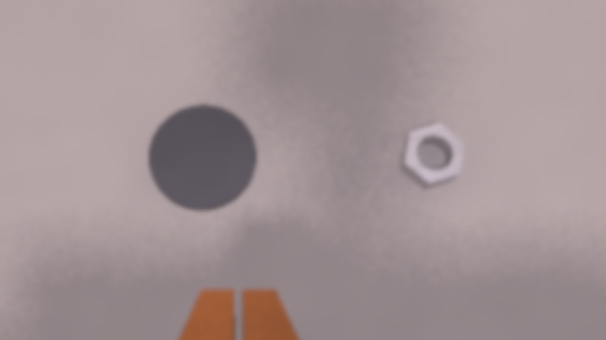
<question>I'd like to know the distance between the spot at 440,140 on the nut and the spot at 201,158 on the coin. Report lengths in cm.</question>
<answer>Straight-line distance, the spot at 440,140 on the nut to the spot at 201,158 on the coin: 5.6 cm.</answer>
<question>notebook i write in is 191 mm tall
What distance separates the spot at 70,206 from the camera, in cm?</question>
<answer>The scene depth at the spot at 70,206 is 20.2 cm.</answer>
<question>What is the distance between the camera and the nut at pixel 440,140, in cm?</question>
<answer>Seen from the camera, the nut at pixel 440,140 lies at a depth of 20.7 cm.</answer>
